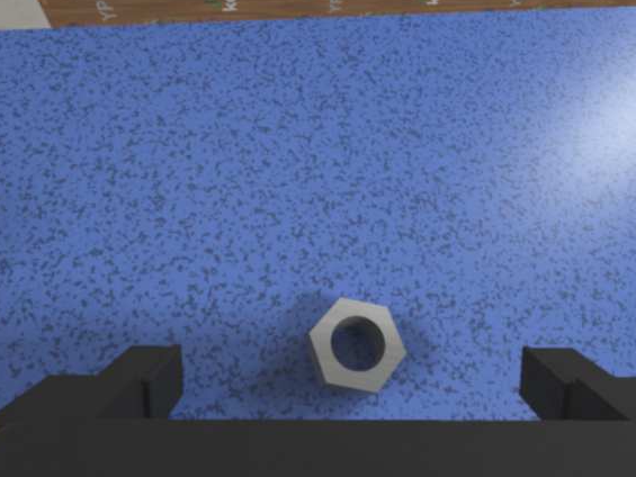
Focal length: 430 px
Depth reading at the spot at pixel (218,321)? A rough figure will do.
17 centimeters.
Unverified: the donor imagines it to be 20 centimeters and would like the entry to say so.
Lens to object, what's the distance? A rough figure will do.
17 centimeters.
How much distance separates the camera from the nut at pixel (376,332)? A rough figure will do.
17 centimeters.
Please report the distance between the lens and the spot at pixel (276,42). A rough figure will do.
25 centimeters.
